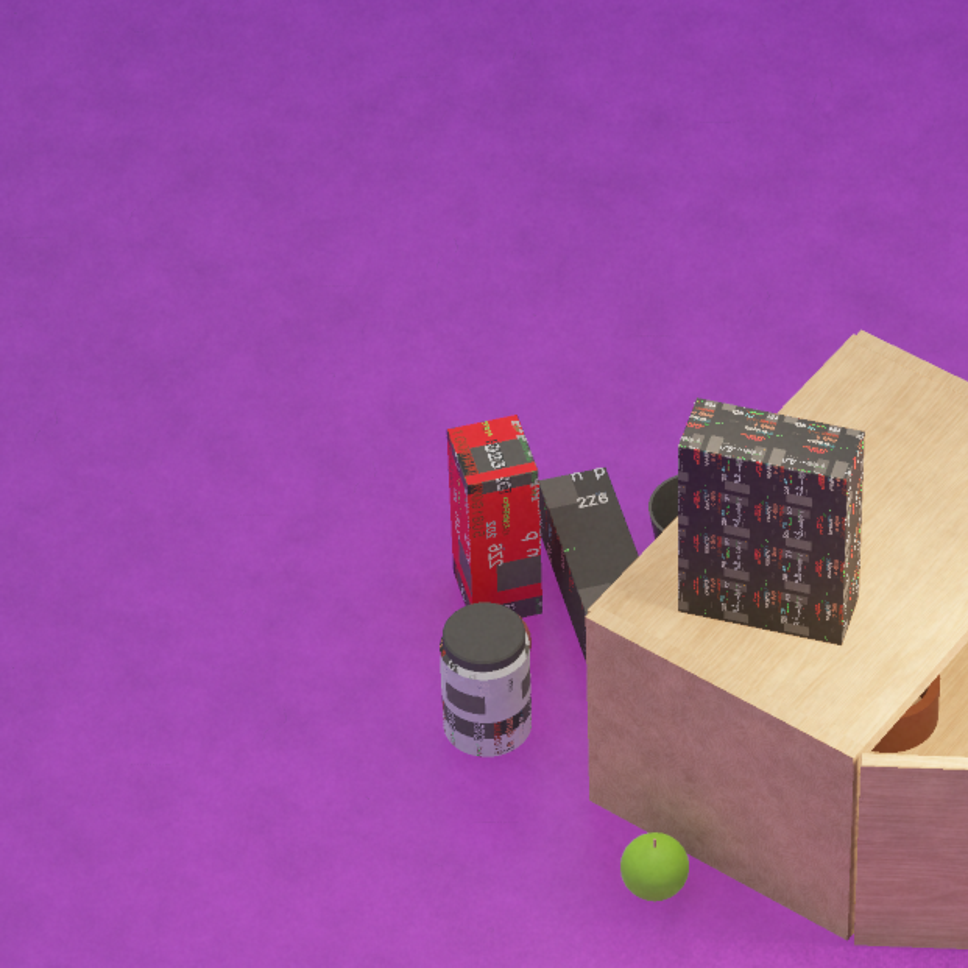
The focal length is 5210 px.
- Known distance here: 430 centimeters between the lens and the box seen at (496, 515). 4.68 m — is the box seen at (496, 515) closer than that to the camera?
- Yes.
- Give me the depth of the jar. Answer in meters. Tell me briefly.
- The depth is 4.22 m.
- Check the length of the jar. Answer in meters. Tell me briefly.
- 0.13 m.
